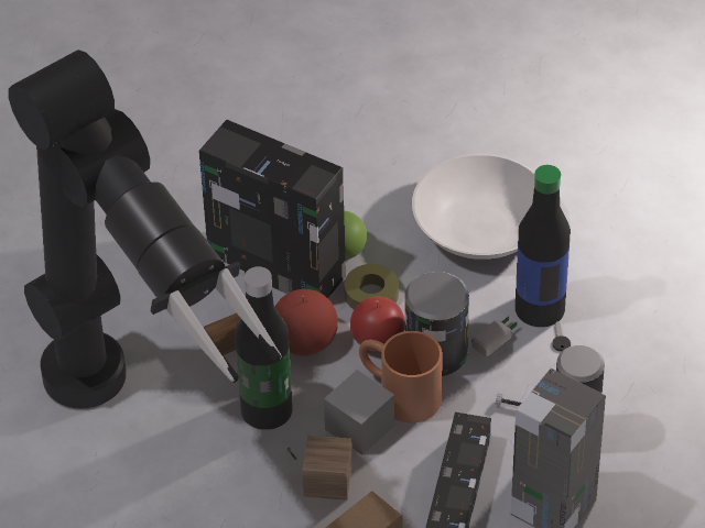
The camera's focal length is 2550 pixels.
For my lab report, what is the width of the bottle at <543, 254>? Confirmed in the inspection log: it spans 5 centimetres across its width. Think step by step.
Physical size = 5.0 cm, as given
No estimate is needed, so the answer is 5.0 cm.
